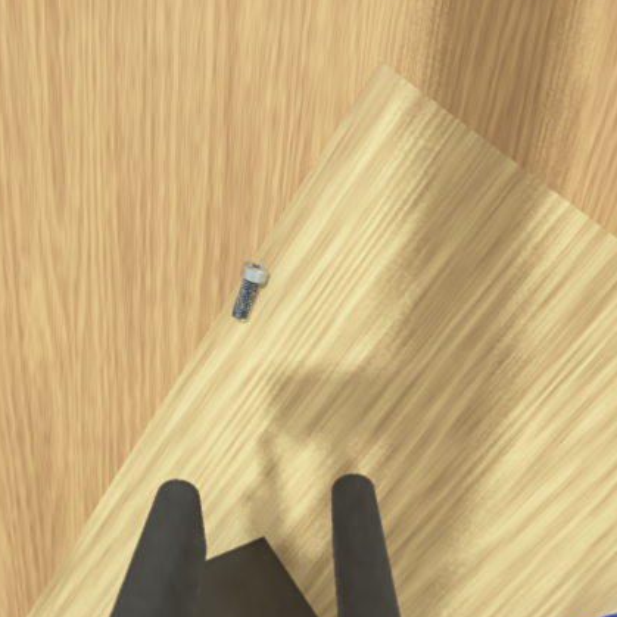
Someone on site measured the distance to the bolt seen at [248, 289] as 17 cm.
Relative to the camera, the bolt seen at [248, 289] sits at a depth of 17 cm.
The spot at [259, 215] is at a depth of 17 cm.
